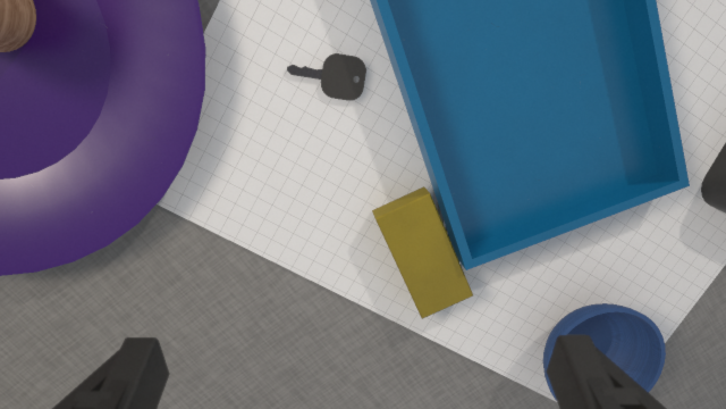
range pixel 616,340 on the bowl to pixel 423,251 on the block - 167 millimeters
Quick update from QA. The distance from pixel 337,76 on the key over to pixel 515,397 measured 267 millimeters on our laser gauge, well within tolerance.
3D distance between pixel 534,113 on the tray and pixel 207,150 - 205 millimeters
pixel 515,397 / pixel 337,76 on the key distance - 267 millimeters
